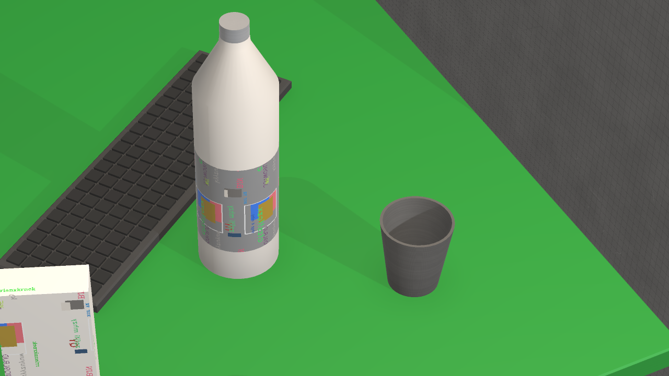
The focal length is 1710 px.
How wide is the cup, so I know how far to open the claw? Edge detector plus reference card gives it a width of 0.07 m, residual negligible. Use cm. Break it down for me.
Real span = 7.0 cm (from the question)
No estimate is needed, so the answer is 7.0 cm.
